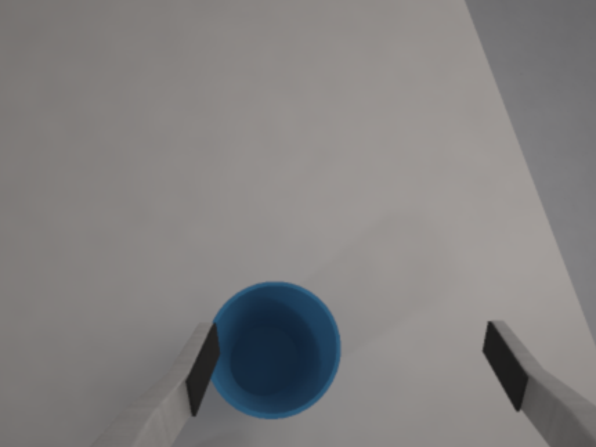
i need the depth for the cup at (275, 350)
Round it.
That's 0.32 m.
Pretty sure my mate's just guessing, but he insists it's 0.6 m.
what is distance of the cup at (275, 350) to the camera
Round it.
0.32 m.
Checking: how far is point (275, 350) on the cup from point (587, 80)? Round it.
Just about 2.54 m.
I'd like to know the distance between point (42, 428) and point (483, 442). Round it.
Somewhere around 0.34 m.
